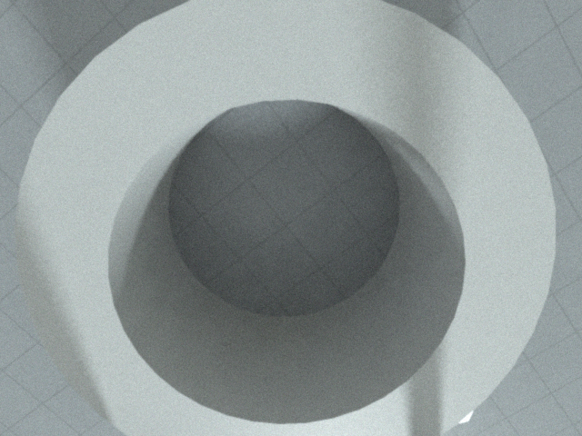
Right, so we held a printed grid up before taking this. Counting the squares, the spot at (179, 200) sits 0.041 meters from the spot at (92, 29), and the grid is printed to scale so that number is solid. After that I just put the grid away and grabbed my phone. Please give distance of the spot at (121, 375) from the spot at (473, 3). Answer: ~0.101 meters.
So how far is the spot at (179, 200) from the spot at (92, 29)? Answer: 0.041 meters.
